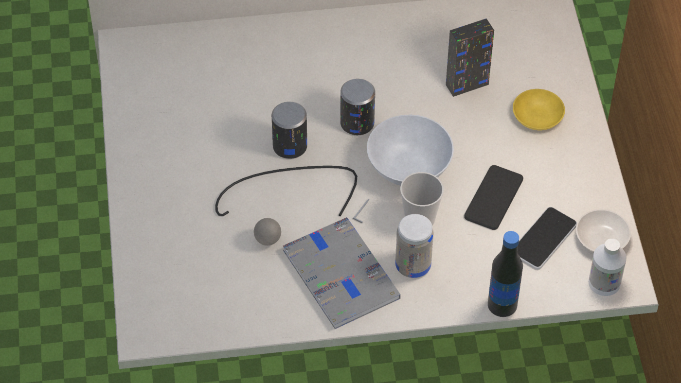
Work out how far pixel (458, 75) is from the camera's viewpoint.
392 centimetres
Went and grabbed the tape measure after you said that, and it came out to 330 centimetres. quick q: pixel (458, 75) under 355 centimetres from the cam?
Yes
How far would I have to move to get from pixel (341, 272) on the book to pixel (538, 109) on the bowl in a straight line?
52 centimetres
